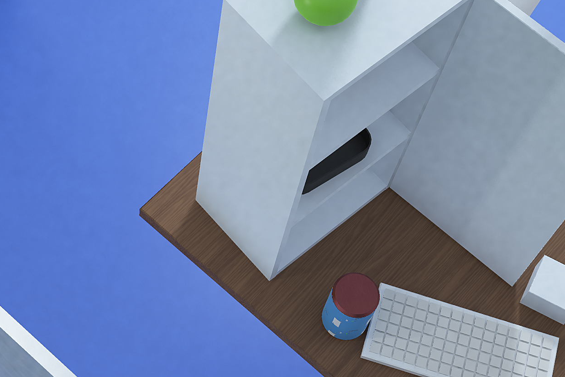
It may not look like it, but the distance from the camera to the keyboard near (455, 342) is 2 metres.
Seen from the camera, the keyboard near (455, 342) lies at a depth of 2 metres.
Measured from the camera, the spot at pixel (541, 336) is 2.02 metres away.
